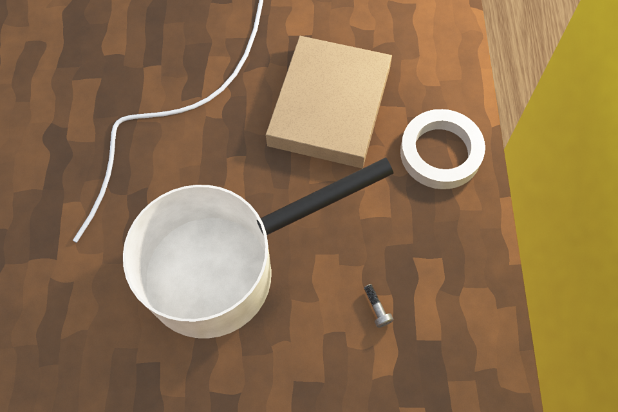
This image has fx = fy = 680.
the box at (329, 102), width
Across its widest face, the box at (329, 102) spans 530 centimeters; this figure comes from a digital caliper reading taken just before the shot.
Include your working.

530 centimeters can't be right, so I'll go by the picture.
Distance ≈ 94.2 cm
Edges: (282, 87), (377, 113)
Size in pixels = √((377 - 282)² + (113 - 87)²) = 98 px
Actual size = distance · size in pixels / focal length = 94.2 · 98 / 680 = 13.6 cm
